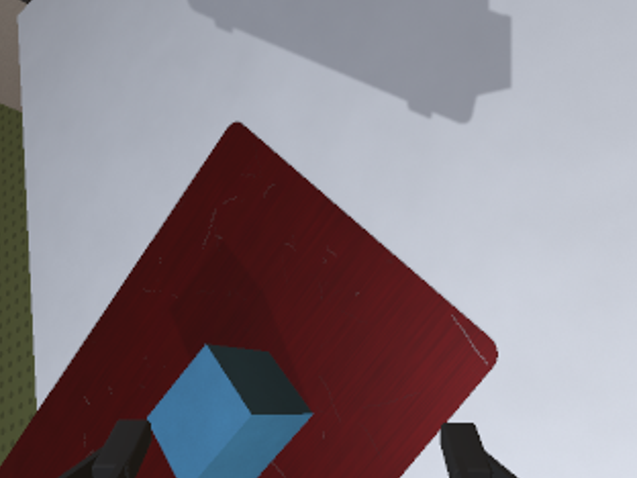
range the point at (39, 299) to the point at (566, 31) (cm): 41.1
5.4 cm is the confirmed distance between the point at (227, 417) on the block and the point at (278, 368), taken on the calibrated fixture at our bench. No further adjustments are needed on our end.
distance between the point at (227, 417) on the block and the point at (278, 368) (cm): 5.4
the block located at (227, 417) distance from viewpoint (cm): 27.1
